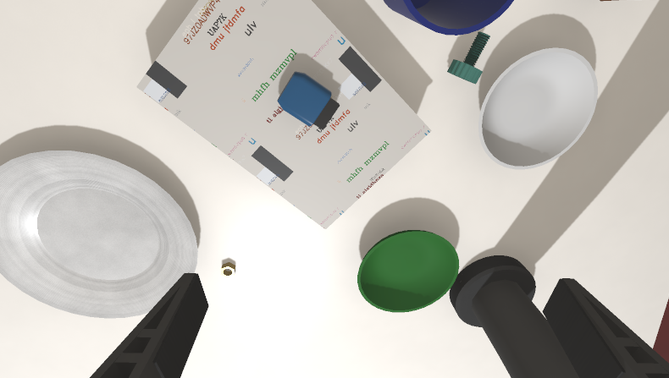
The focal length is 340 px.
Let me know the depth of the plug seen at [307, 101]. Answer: 9 inches
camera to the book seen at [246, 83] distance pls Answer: 9.1 inches
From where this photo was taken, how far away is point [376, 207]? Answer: 12.8 inches
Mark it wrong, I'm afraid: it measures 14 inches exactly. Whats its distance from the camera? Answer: 14 inches
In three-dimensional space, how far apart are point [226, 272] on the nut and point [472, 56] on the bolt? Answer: 12.5 inches
